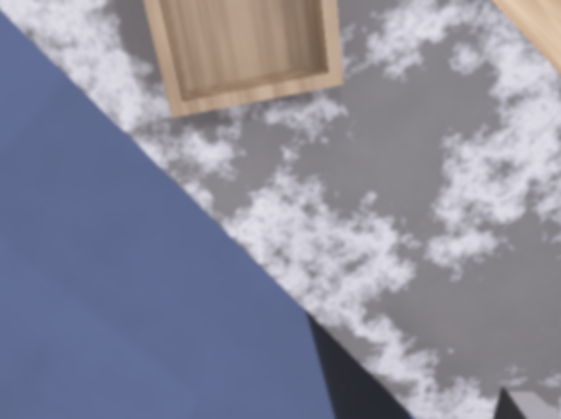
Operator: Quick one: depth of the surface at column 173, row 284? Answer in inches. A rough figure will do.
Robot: 52 inches
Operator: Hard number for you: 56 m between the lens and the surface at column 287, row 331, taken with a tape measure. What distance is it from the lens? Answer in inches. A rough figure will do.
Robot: That 56 m doesn't fit this picture. I'd estimate 56 inches.
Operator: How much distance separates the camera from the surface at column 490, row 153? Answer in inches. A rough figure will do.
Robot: 12 inches
